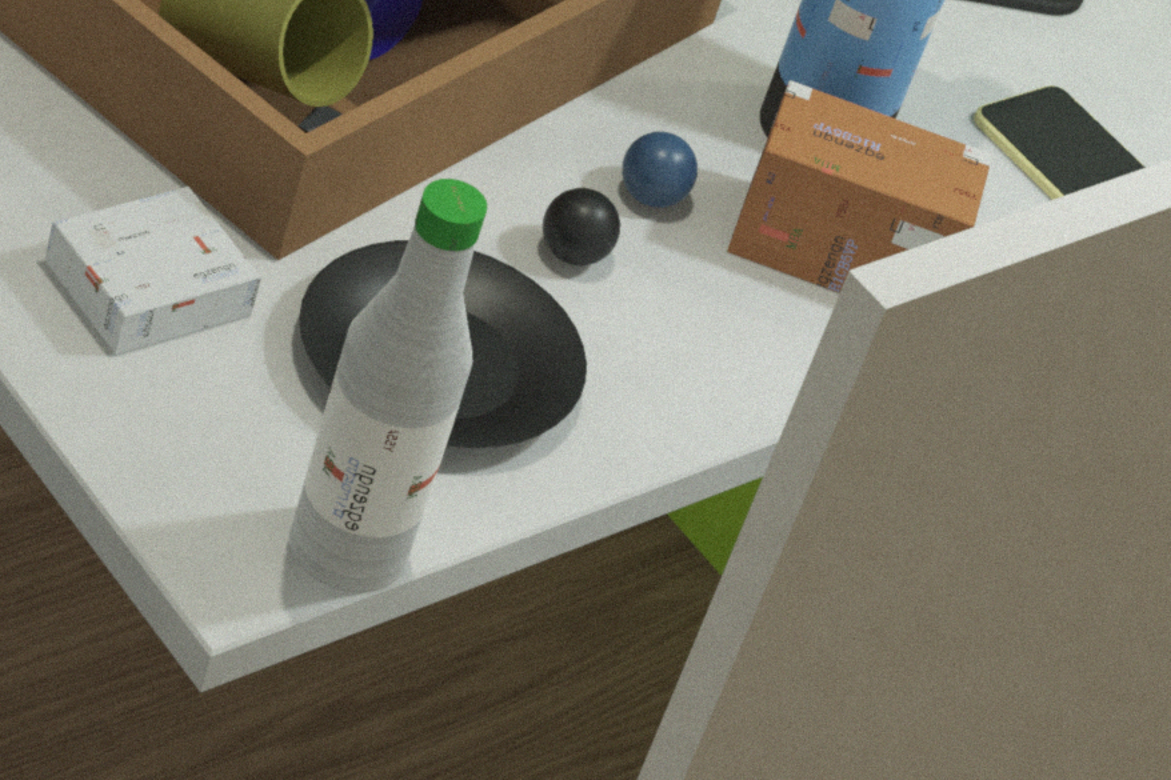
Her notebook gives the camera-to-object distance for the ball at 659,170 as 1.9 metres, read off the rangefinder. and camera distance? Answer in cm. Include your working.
Distance = 190.0 cm (as stated)
Answer: 190.0 cm
